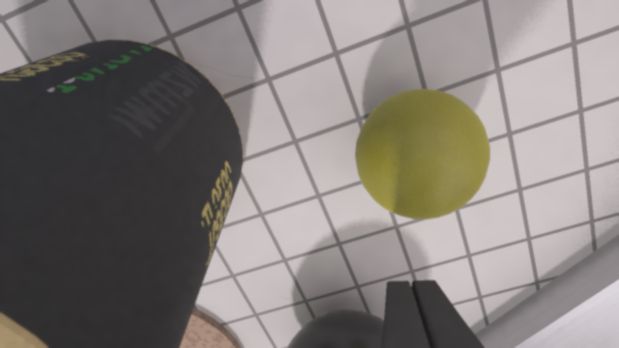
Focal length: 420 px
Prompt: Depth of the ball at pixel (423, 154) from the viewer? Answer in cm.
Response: 11 centimetres.

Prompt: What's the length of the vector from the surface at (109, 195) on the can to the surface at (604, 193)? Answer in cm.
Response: 16.8 centimetres.

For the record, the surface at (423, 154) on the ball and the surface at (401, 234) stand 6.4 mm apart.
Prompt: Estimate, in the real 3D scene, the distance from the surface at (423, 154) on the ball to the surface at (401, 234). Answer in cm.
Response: I think there's been a mix-up: it looks like 6.4 centimetres, not 6.4 mm.

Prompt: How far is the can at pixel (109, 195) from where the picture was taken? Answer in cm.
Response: 7 centimetres.

